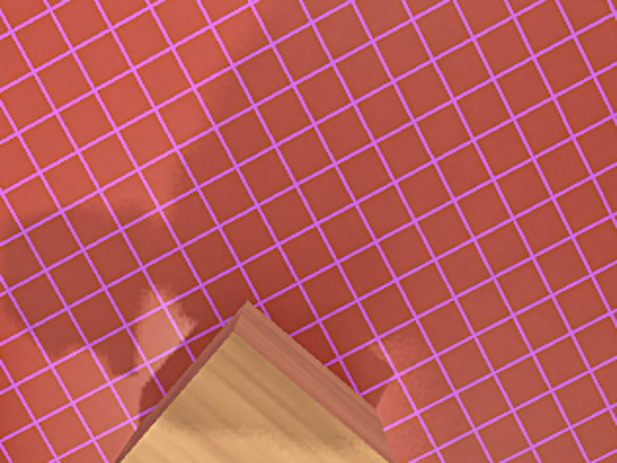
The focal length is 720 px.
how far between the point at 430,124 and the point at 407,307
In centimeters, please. around 5.9 cm
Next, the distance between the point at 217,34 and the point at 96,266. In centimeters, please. around 8.3 cm
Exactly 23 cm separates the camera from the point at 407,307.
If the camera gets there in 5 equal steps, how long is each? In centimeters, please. 4.6 cm
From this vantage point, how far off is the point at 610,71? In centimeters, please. around 22.8 cm
